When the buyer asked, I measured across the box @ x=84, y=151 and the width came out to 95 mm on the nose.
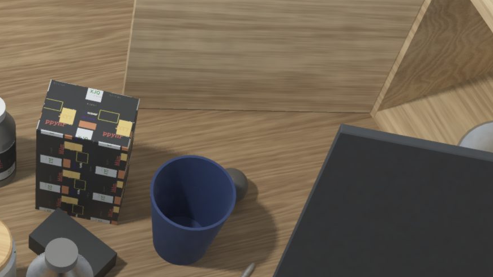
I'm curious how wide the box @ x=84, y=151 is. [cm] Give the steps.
True size ≈ 9.5 cm (from the question)
No estimate is needed, so the answer is 9.5 cm.
